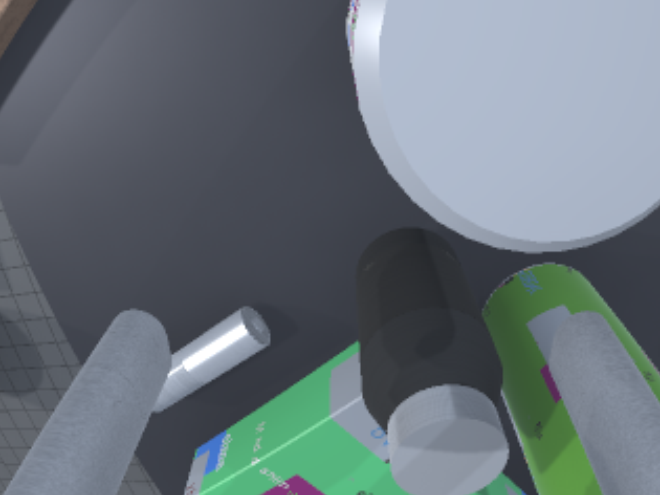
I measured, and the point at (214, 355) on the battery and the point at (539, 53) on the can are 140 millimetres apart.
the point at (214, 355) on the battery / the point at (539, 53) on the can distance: 140 millimetres
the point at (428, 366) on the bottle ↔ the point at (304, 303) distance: 75 millimetres
